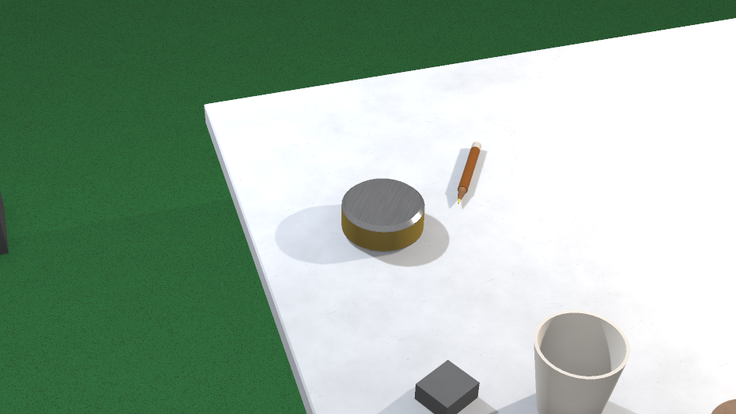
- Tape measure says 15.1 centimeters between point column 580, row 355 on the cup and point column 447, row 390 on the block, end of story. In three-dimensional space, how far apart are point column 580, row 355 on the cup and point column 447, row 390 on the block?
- 15.1 centimeters
